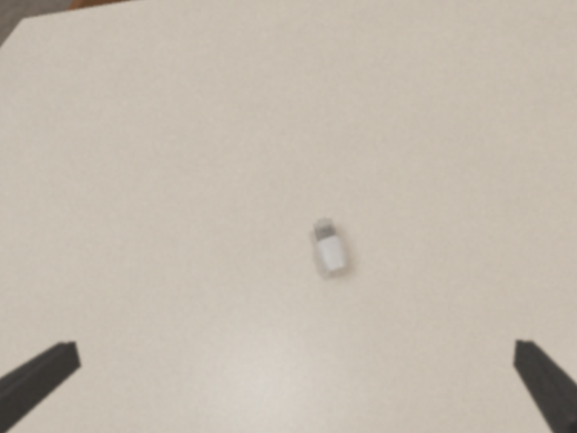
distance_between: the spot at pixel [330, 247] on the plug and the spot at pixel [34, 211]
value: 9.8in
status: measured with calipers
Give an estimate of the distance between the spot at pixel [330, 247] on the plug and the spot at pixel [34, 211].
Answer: 9.8in
